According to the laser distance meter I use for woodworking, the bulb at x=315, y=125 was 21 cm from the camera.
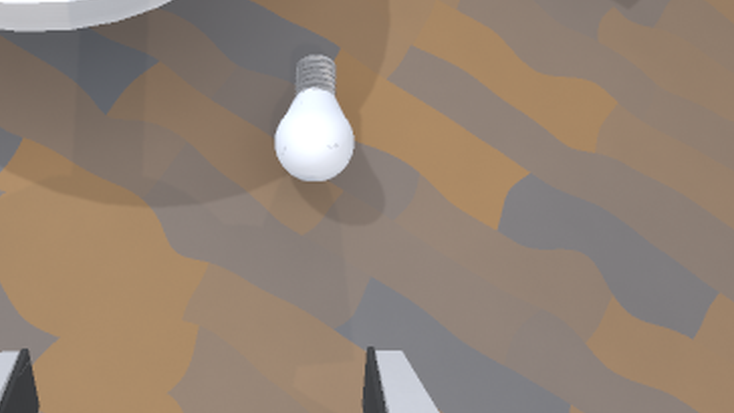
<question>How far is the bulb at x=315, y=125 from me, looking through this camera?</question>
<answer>That's 21 cm.</answer>
